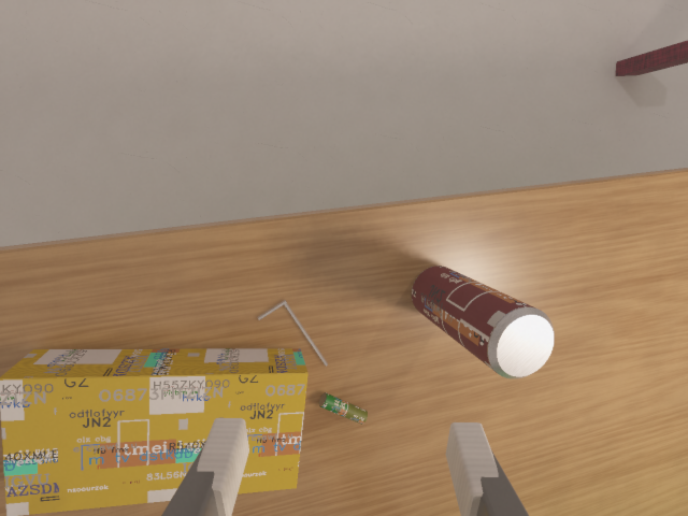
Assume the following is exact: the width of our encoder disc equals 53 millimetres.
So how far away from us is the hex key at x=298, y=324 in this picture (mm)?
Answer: 356 millimetres or so.
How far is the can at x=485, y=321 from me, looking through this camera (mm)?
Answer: It's 267 millimetres away.
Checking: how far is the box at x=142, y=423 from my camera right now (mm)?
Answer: Looks like 294 millimetres.
